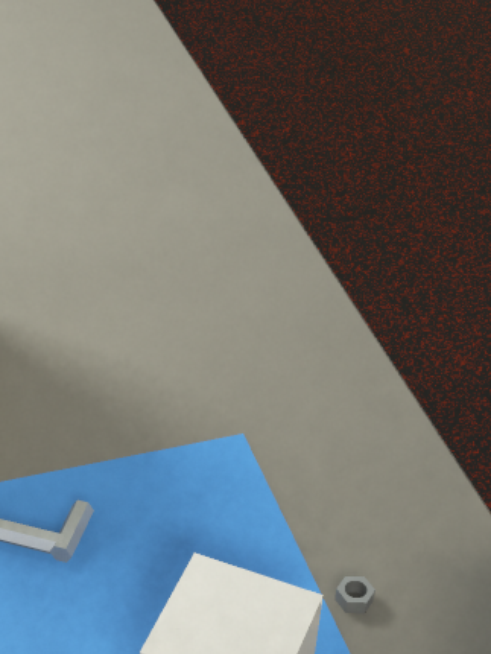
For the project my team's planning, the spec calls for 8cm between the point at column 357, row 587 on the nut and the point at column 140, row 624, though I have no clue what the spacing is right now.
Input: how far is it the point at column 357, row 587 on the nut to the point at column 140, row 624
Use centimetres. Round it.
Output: 9
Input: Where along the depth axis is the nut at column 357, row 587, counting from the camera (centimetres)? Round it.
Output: 54
